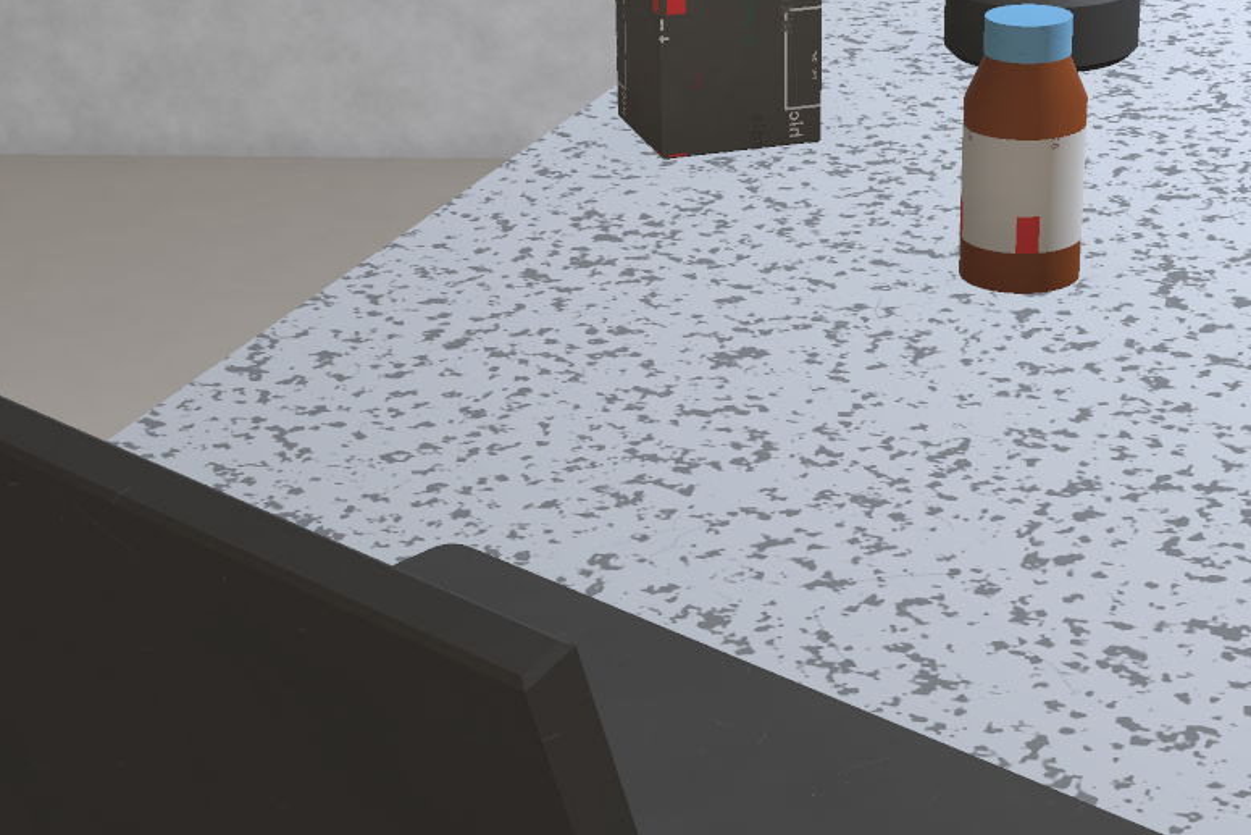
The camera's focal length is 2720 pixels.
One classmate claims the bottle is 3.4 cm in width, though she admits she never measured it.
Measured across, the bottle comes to 4.3 cm.
